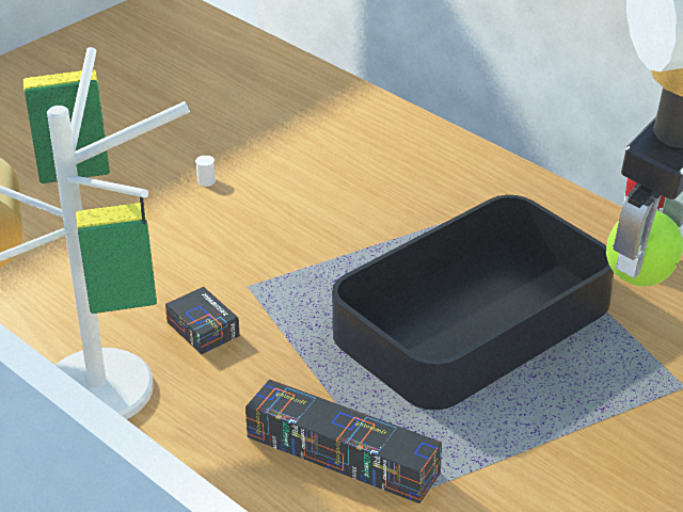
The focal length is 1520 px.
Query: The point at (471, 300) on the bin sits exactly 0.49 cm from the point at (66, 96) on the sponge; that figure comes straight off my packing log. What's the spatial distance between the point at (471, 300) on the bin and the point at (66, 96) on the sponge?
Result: About 0.49 meters, going by the photo. Is 0.49 cm a typo?
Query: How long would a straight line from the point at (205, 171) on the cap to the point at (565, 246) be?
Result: 0.44 meters.
